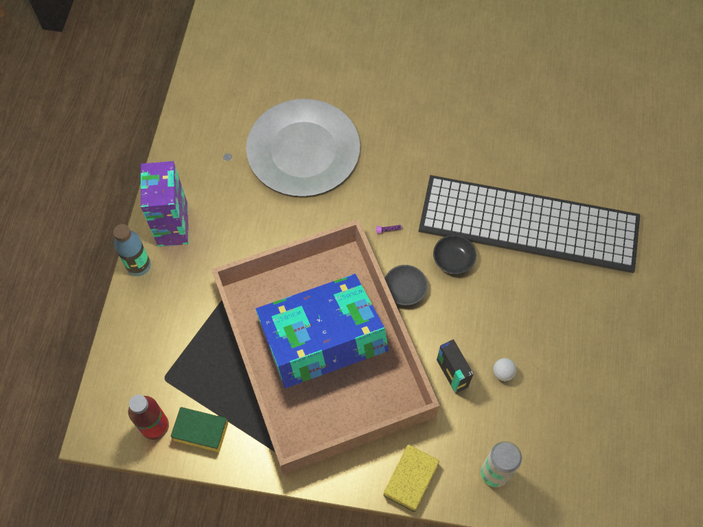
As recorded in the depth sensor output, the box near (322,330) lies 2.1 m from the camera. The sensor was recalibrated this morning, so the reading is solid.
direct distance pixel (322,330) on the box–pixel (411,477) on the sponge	0.4 m.
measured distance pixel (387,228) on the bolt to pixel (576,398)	0.6 m.
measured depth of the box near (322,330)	2.1 m.
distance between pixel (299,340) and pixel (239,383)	0.2 m.
